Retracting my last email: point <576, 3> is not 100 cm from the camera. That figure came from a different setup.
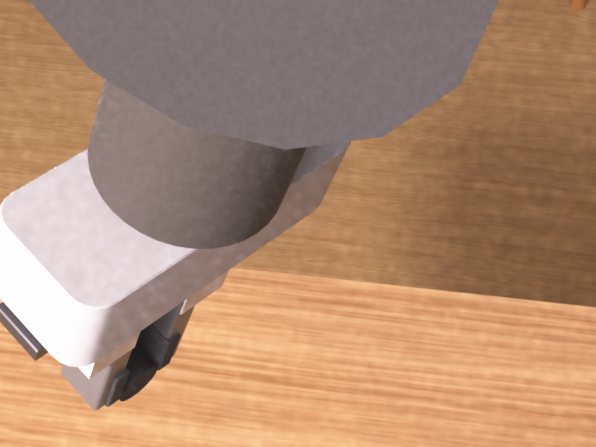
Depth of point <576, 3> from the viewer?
238 cm.
